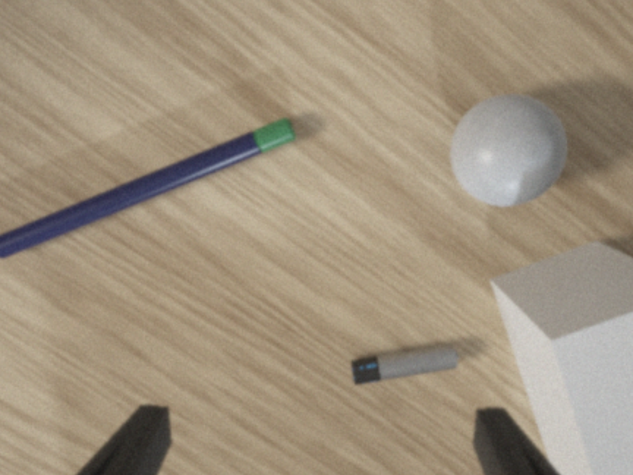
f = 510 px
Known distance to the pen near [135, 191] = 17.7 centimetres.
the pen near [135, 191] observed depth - 17.7 centimetres.
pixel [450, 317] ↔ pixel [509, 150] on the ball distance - 7.6 centimetres.
